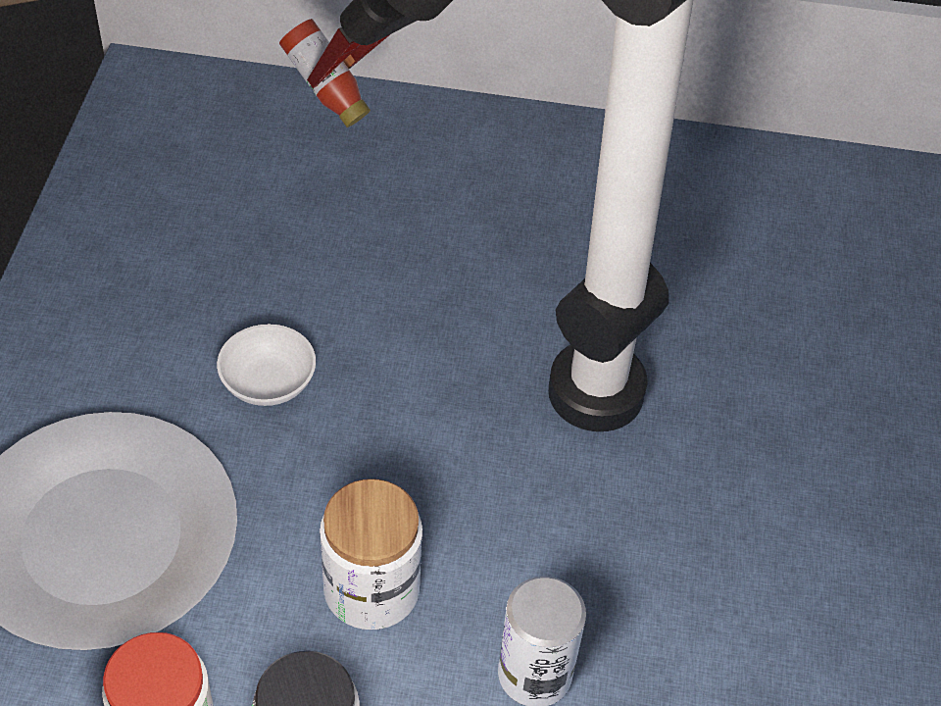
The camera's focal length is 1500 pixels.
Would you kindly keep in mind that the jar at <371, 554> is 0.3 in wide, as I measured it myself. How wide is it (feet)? About 0.3 ft, going by the photo. Is 0.3 in a typo?
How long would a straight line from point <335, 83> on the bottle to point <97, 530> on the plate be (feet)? 1.6 ft
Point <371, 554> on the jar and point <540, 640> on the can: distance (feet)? 0.5 ft
